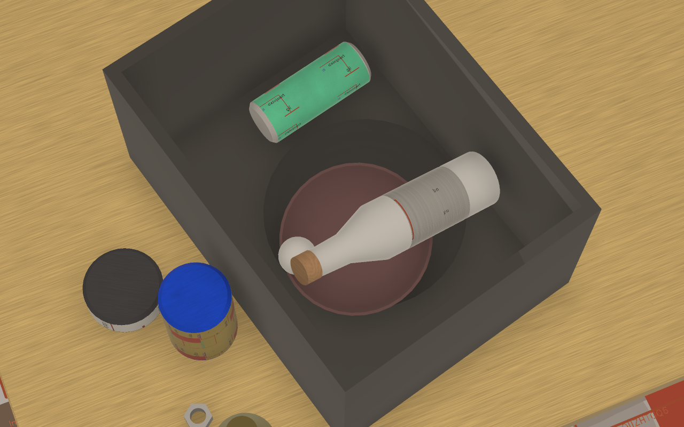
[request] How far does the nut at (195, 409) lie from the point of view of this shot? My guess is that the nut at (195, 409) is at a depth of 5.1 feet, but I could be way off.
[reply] Somewhere near 5.3 feet.
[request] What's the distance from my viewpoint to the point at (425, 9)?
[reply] Roughly 5 feet from the viewpoint.
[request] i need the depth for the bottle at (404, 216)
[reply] Maybe 5 feet.
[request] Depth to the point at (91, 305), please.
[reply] That's 5.3 feet.
